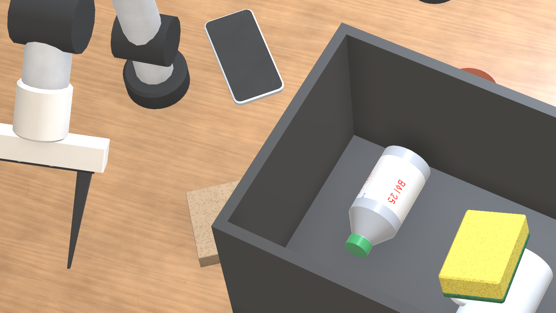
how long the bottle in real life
~0.14 meters

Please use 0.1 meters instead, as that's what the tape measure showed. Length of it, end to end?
0.1 meters

